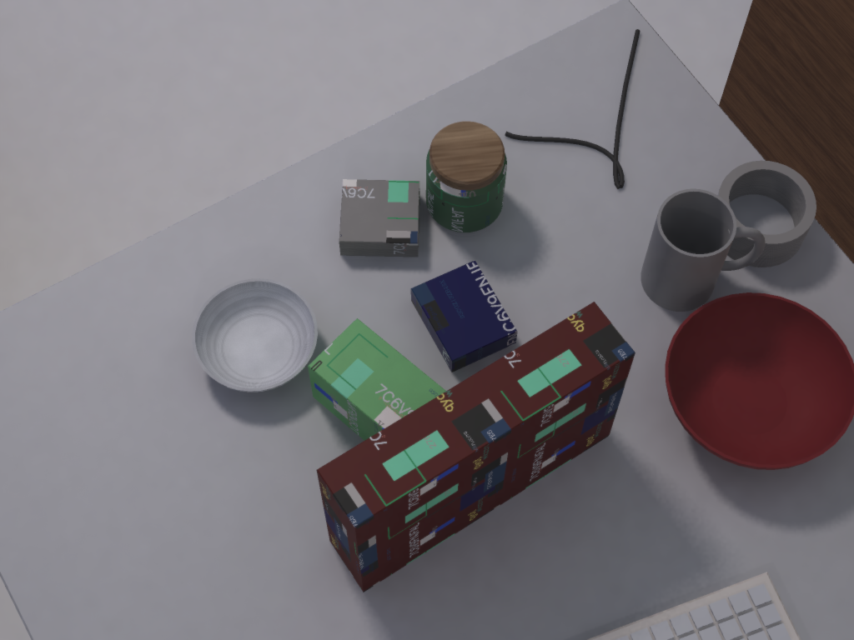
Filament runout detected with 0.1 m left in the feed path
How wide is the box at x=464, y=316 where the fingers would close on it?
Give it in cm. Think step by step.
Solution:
Depth ≈ 136.9 cm
Edges: (430, 334), (497, 296)
Span in pixels = √((497 - 430)² + (334 - 296)²) = 77 px
Focal length ≈ 1420 px
Physical span = depth × span in pixels / focal length = 136.9 × 77 / 1420 = 7.4 cm
